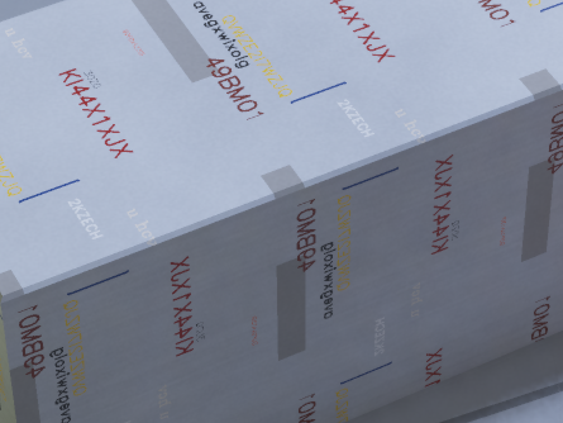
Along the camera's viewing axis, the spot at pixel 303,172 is 0.454 m out.
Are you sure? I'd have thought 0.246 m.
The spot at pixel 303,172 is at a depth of 0.454 m.
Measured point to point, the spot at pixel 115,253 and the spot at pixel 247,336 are 0.043 m apart.
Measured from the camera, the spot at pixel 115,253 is 0.441 m away.
